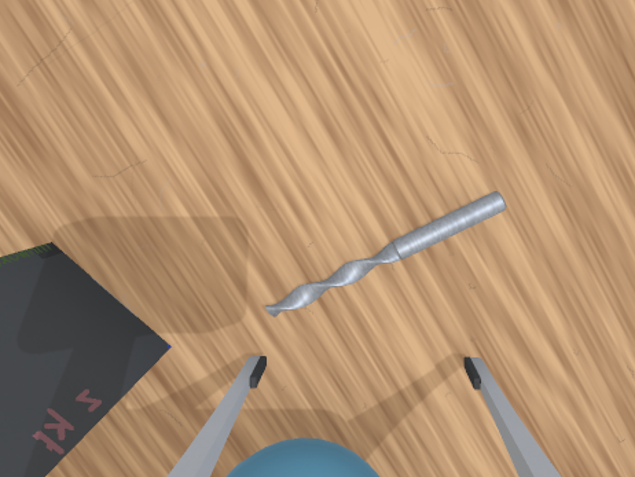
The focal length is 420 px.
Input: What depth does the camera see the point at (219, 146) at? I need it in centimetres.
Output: About 15.7 cm.
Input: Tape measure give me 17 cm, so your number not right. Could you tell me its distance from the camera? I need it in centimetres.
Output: 17 cm.
